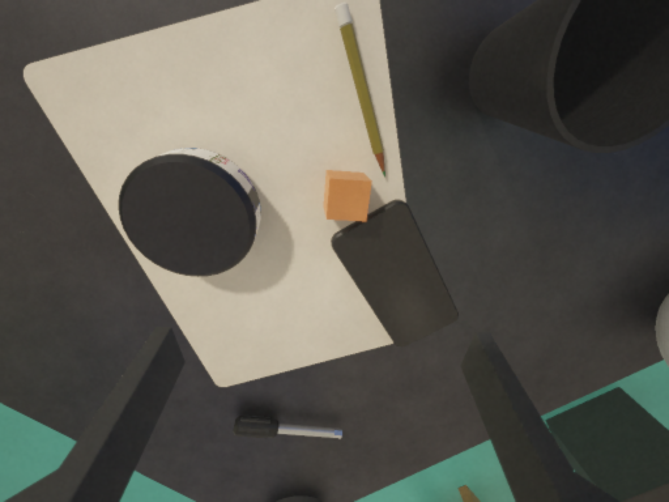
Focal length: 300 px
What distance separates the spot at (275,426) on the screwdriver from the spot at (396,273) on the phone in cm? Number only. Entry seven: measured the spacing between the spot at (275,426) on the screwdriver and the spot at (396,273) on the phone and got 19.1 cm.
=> 19.1
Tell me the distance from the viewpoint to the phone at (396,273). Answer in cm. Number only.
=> 22.6
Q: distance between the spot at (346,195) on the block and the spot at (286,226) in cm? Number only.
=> 5.4
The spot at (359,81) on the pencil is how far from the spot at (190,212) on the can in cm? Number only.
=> 12
